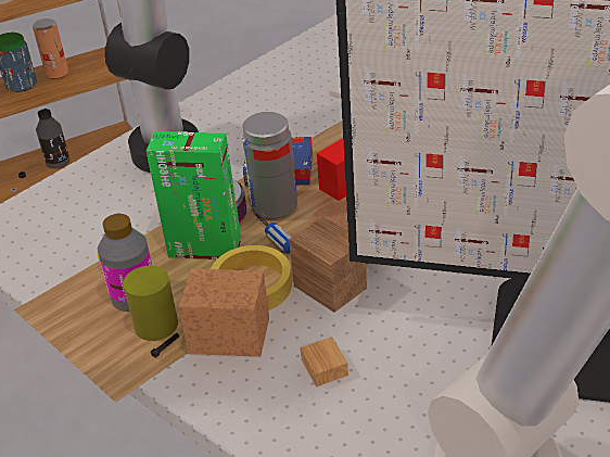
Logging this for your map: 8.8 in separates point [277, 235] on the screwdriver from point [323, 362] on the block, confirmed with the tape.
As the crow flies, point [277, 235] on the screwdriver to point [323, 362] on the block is 8.8 in.
